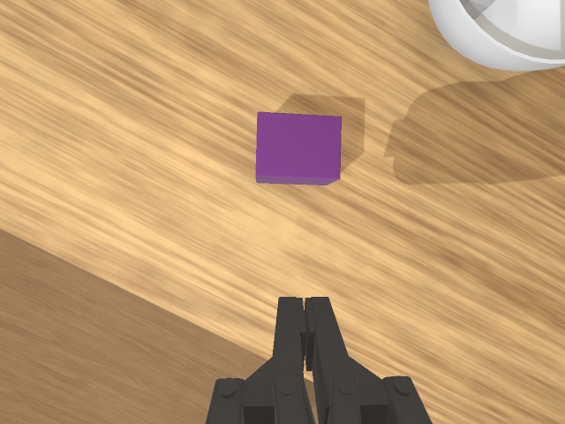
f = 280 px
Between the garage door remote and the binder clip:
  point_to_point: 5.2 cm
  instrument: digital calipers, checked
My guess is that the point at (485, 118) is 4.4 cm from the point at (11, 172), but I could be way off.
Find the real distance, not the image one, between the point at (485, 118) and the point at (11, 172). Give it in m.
0.442 m

